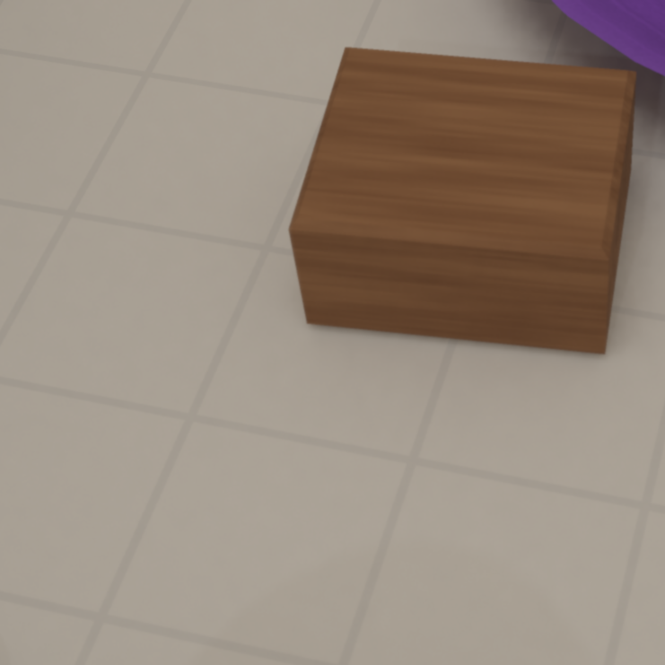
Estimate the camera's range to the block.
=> 243 mm
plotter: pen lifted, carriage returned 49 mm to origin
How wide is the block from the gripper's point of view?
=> 50 mm
